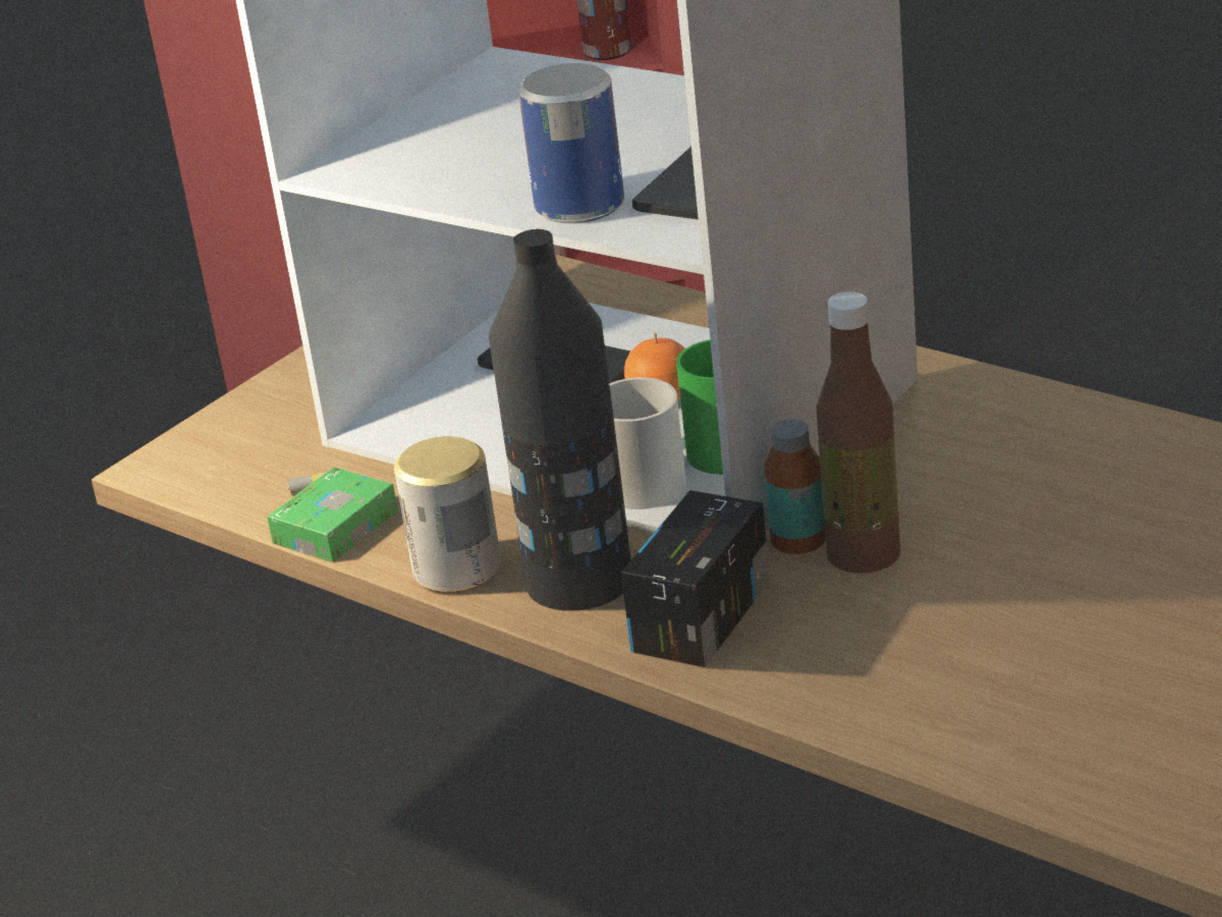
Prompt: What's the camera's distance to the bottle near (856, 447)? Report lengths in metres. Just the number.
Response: 1.92

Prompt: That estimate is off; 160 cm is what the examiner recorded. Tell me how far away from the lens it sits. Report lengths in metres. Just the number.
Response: 1.6

